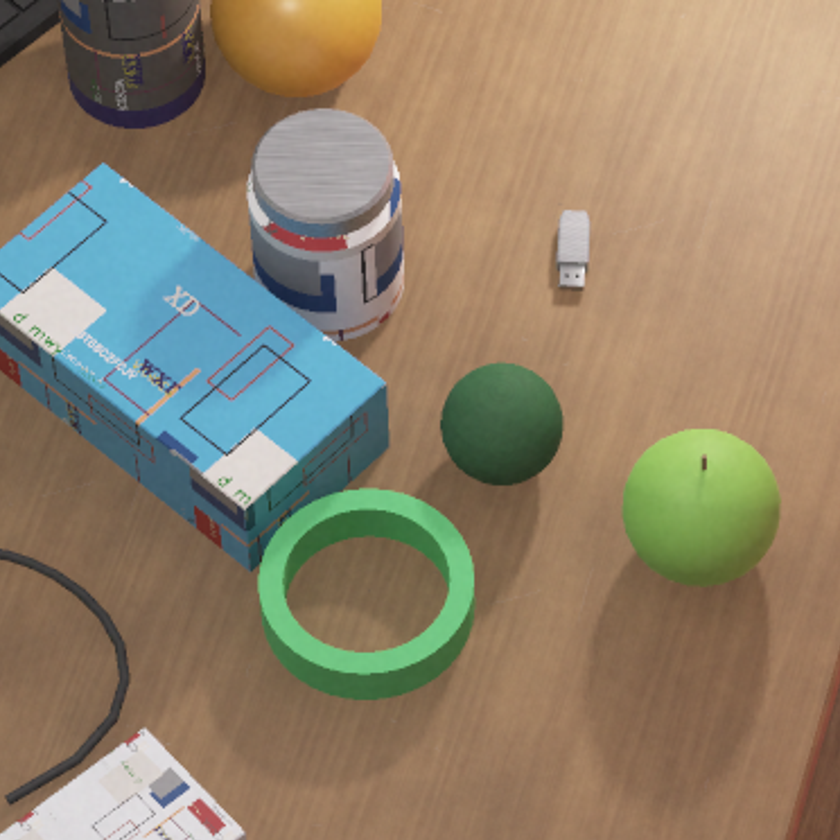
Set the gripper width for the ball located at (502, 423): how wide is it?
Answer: 0.05 m
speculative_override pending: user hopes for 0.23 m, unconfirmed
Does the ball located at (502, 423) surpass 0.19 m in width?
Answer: nope
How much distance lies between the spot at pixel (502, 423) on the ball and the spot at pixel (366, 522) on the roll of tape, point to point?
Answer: 0.08 m
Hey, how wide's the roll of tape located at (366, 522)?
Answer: 0.1 m
